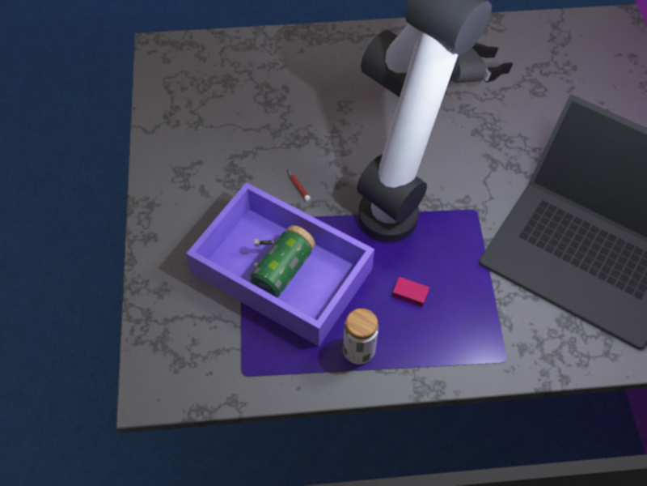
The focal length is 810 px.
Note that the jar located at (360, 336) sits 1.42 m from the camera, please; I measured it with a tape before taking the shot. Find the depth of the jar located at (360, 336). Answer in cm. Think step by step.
Depth: about 142.0 cm (from the question)
There's nothing to calculate: the depth is 142.0 cm.
